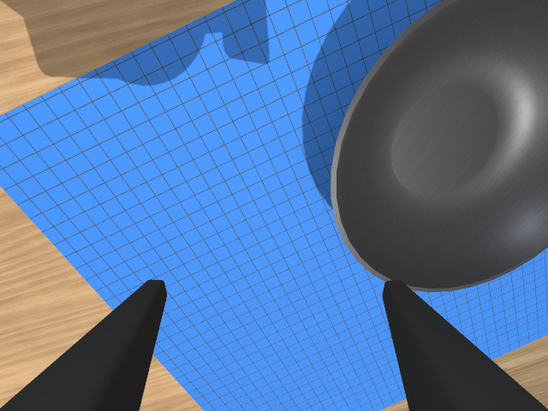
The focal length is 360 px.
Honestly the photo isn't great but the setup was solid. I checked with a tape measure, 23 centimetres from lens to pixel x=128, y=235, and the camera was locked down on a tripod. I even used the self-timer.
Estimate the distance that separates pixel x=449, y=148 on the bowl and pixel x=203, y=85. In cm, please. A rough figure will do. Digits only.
16
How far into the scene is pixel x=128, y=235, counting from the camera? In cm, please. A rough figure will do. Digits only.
23
